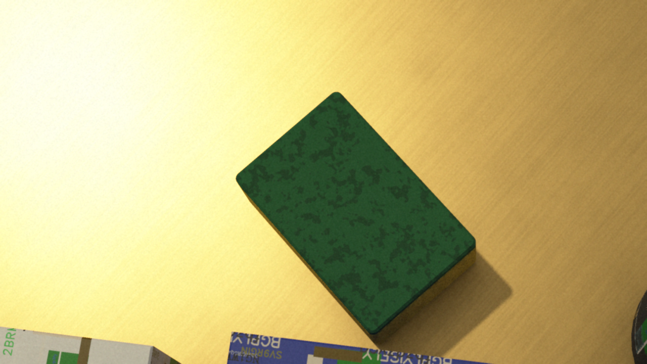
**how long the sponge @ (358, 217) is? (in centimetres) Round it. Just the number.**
9

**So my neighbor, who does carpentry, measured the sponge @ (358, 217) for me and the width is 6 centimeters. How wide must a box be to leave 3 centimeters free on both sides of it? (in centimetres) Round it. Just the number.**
12

